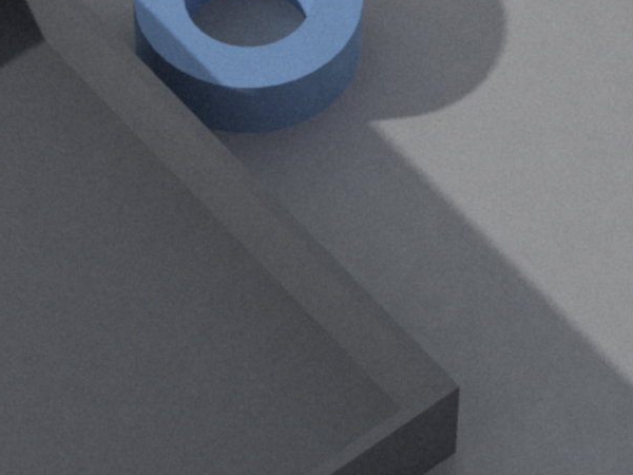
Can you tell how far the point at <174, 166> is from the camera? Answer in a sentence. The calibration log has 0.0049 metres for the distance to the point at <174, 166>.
About 1.26 metres, going by the photo. Is 0.0049 metres a typo?

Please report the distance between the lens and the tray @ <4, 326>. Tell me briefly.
Approximately 1.24 metres.

